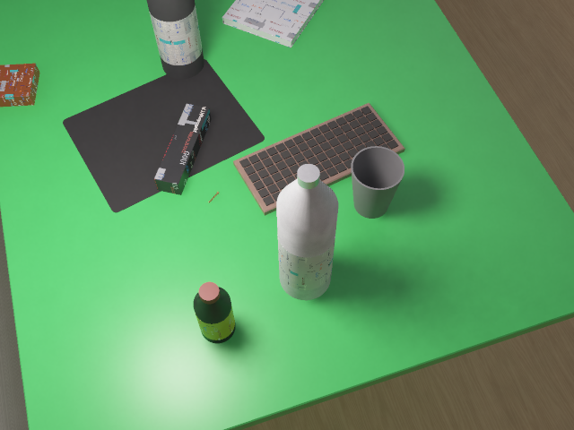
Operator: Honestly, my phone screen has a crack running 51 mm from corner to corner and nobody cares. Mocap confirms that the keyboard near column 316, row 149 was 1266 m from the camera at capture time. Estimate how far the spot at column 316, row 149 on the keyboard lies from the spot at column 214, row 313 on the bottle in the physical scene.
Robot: Approximately 416 mm.
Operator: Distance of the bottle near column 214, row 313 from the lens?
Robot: Approximately 996 mm.
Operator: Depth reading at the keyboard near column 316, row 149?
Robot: It looks closer to 1266 mm, so I'd double-check that 1266 m.
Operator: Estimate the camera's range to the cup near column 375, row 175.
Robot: Approximately 1200 mm.
